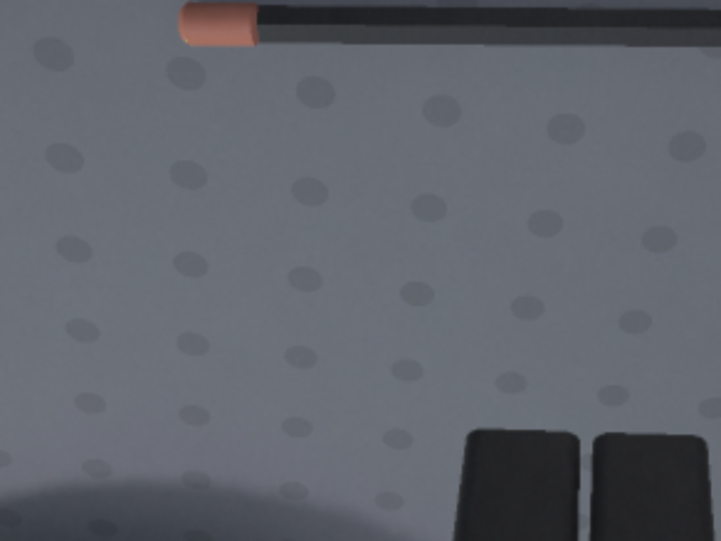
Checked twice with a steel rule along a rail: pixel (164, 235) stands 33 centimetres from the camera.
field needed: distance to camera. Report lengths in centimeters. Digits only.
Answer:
33
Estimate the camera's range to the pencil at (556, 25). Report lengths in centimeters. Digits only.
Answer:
27
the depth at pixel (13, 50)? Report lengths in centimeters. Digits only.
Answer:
30
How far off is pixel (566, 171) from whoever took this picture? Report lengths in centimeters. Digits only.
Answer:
30
